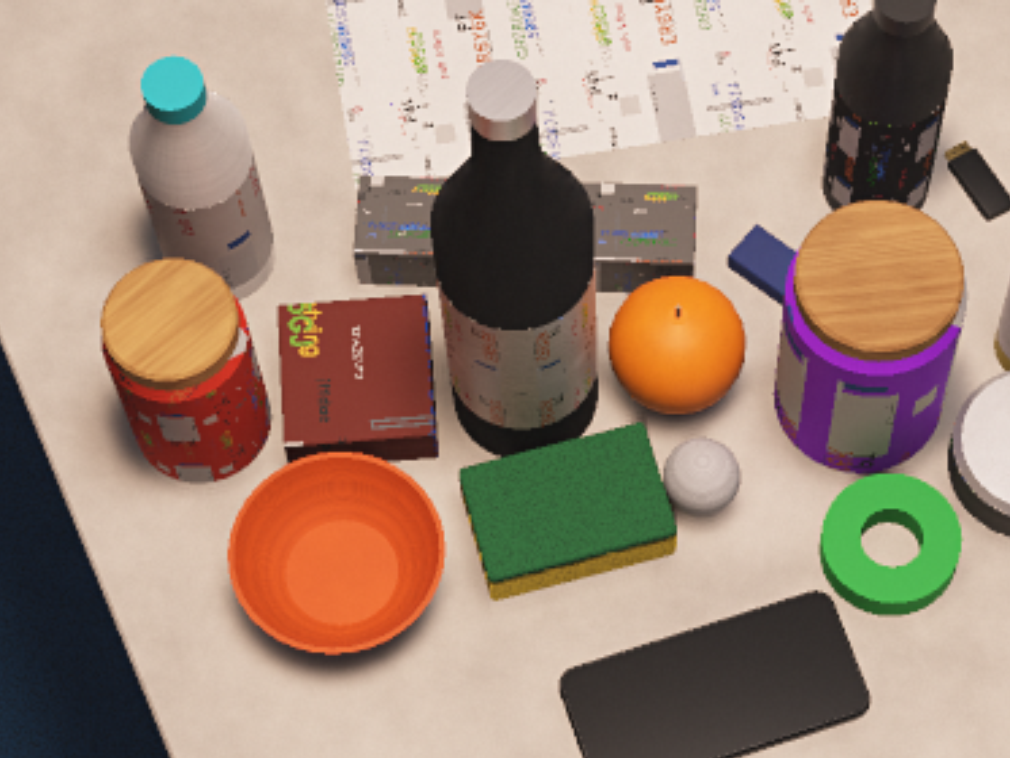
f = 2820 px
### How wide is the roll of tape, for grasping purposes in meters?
0.07 meters

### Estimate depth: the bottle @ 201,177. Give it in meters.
1.38 meters

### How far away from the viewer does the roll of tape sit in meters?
1.43 meters

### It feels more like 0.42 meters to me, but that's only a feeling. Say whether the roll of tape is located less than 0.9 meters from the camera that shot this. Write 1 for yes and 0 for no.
0

